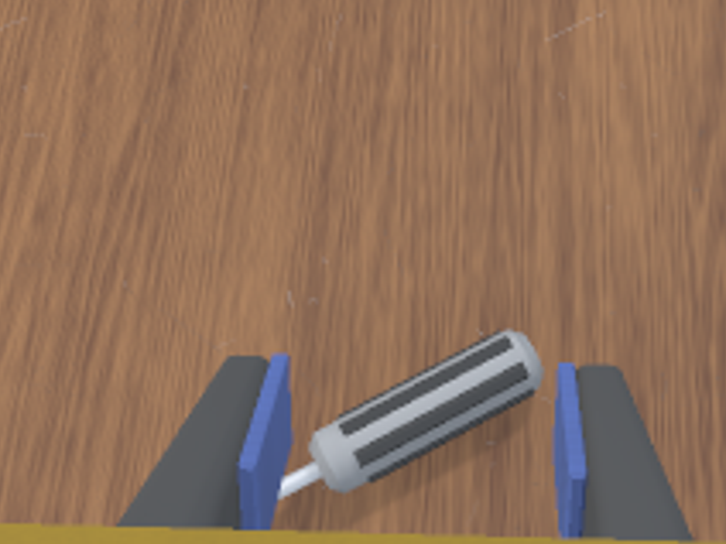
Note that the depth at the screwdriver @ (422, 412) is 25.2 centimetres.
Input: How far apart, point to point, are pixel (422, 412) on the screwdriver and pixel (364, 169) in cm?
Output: Around 6.9 centimetres
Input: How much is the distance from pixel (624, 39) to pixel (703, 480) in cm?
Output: Around 11.2 centimetres
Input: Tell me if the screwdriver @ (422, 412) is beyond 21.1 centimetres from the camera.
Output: Yes
